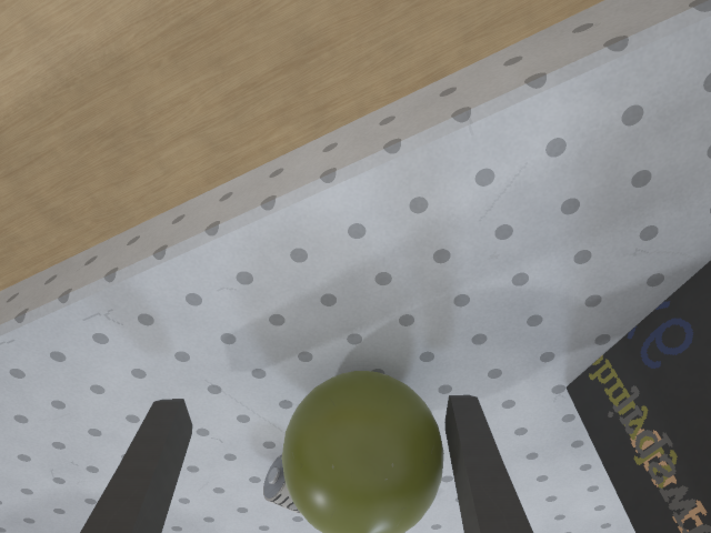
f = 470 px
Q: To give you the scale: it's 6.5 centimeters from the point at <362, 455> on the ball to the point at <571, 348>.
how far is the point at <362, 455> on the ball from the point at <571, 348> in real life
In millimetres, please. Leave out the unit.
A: 65
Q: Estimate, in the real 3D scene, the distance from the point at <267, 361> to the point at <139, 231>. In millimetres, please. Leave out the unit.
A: 50
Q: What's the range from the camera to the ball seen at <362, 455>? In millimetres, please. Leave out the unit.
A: 100
